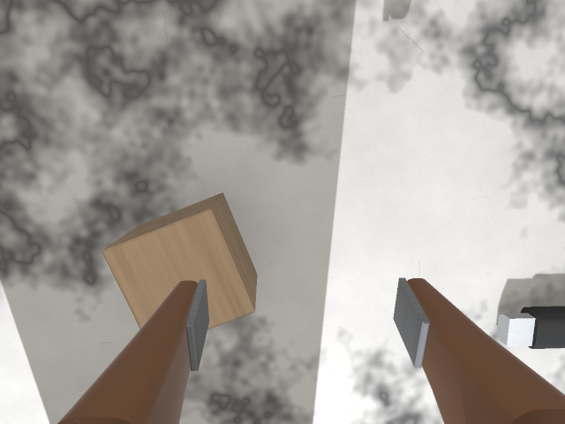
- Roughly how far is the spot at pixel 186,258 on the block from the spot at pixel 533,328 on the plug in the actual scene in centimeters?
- From the spot at pixel 186,258 on the block to the spot at pixel 533,328 on the plug it is 18 cm.
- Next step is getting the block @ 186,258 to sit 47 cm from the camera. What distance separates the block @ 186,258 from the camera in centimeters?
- The z-distance from the camera to the block @ 186,258 is 16 cm.
